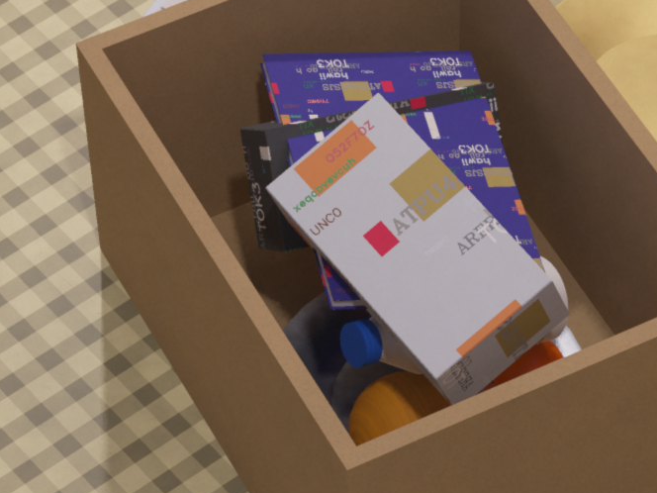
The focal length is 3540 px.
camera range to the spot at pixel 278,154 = 2.37 m.
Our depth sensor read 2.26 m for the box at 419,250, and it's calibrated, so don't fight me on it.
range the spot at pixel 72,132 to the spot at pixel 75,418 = 0.26 m.
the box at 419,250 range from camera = 2.26 m.
